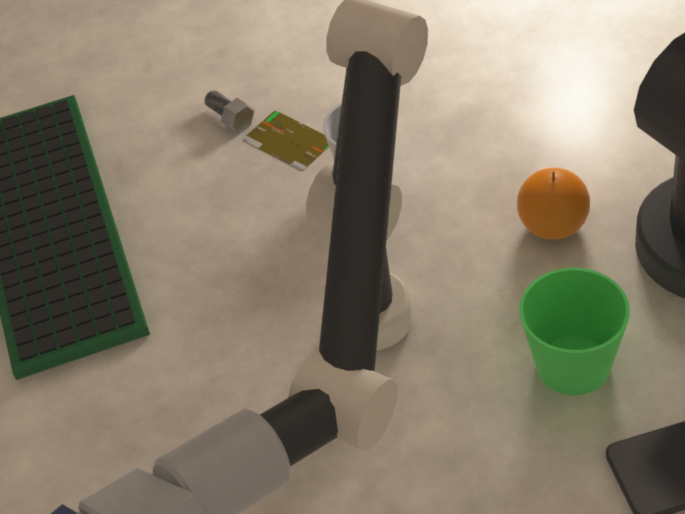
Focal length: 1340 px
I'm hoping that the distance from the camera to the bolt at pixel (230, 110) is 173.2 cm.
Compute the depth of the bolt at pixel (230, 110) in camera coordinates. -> 141.3 cm
